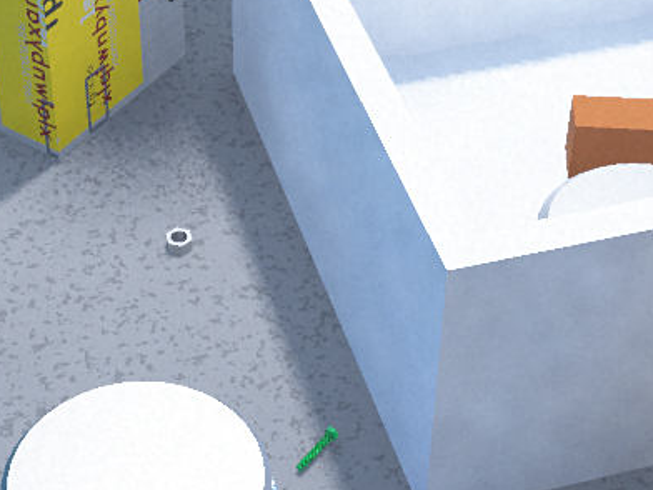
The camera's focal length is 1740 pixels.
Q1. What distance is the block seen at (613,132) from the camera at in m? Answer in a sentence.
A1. That's 0.715 metres.

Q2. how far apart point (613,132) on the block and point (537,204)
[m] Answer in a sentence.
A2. They're about 0.043 metres apart.

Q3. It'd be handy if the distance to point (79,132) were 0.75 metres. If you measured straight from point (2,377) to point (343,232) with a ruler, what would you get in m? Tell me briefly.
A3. 0.138 metres or so.

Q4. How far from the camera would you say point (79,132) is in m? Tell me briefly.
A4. Depth: 0.743 metres.

